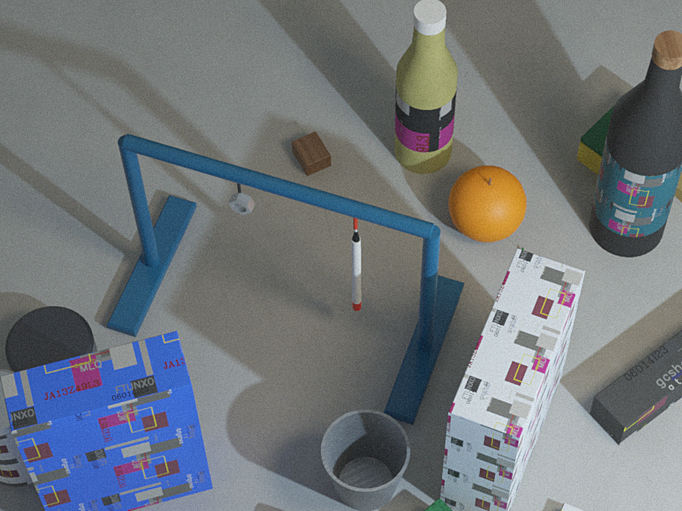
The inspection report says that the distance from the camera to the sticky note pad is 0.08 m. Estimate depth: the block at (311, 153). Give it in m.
Estimated at 1.76 m.

